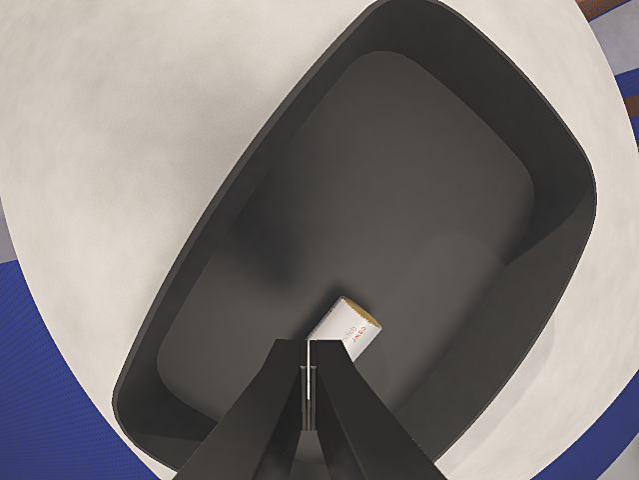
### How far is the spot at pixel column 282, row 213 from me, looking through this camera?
Around 14.4 cm

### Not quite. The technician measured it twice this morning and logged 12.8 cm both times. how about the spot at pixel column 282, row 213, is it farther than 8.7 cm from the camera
Yes

